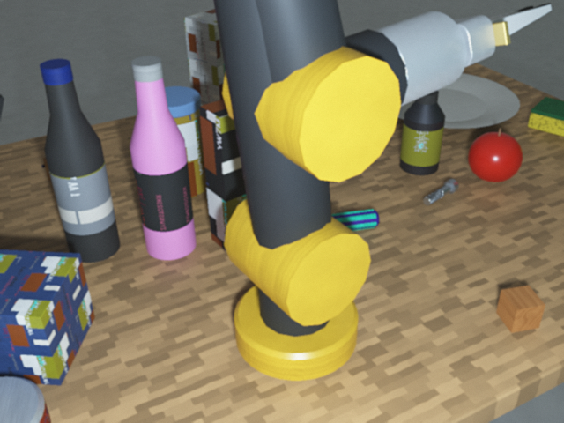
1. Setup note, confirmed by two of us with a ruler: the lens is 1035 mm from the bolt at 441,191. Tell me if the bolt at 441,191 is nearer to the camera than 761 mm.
no
